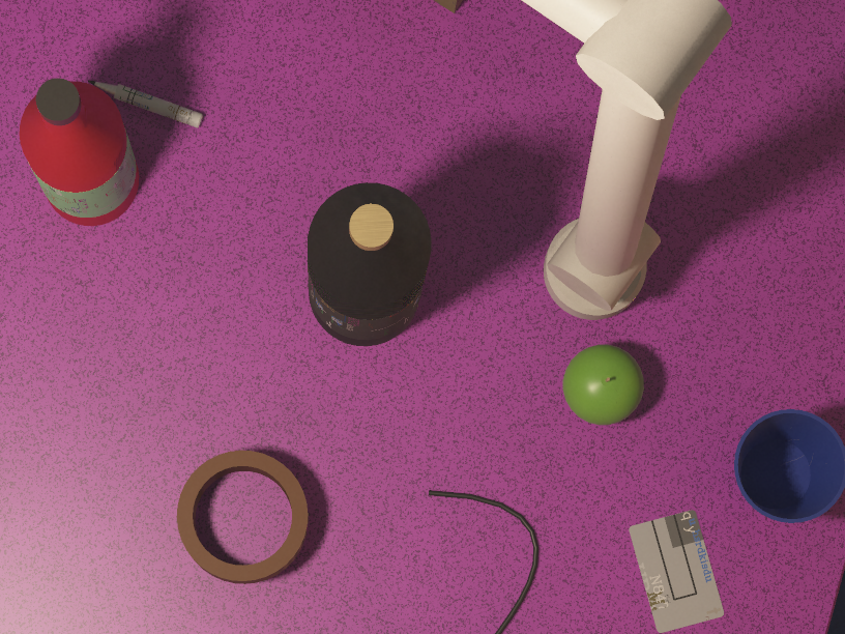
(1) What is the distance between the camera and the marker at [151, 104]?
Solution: Roughly 233 centimetres
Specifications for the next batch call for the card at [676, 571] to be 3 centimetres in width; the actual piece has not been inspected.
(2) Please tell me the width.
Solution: Roughly 5 centimetres
